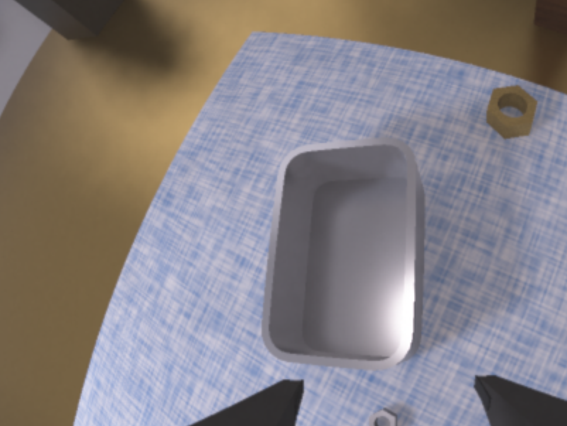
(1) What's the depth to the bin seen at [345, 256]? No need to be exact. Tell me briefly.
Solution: Around 11 in.
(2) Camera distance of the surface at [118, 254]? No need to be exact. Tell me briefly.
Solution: 60 in.
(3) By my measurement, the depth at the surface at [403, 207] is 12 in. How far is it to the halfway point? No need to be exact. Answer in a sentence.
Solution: That would be 6 in.
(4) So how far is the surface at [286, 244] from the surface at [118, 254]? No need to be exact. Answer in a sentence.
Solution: I get 61 in.
